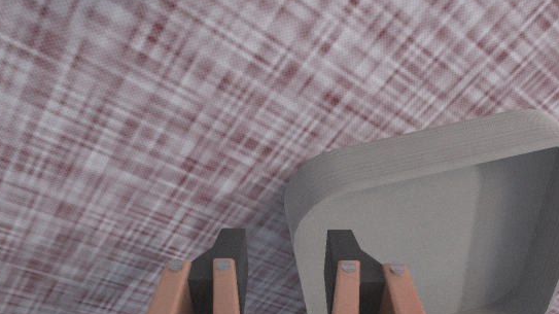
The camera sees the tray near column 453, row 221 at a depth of 21.3 cm.
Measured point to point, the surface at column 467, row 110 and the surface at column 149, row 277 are 17.1 cm apart.
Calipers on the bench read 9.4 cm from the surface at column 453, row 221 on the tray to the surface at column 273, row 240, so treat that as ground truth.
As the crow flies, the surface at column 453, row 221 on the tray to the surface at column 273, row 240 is 9.4 cm.
